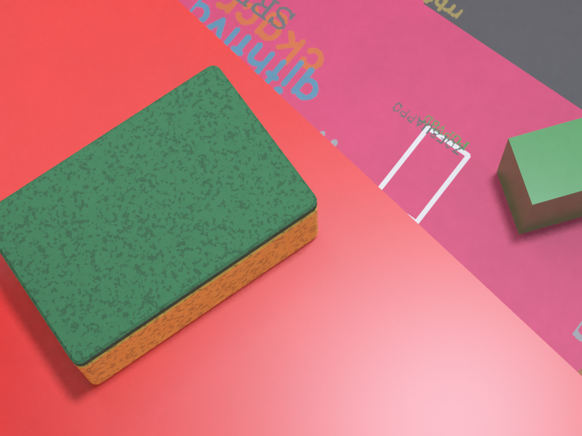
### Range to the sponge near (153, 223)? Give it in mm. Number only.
489

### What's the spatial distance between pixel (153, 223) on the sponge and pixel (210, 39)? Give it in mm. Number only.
101

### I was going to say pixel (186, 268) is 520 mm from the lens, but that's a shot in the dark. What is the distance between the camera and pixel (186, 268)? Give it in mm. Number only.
483

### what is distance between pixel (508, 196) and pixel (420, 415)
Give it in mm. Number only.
91

